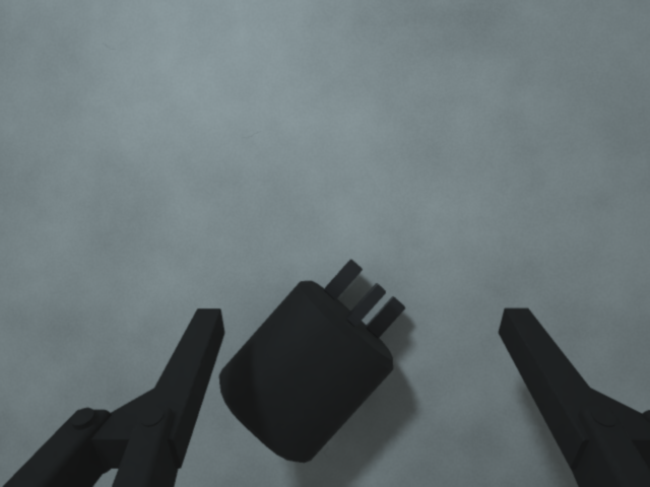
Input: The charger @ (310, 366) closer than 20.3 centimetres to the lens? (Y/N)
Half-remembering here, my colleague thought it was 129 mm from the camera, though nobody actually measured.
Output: Y
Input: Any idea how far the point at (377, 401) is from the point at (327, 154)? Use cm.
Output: about 10.5 centimetres
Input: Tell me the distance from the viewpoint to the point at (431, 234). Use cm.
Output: about 17 centimetres
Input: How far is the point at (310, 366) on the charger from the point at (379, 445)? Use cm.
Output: about 6.5 centimetres
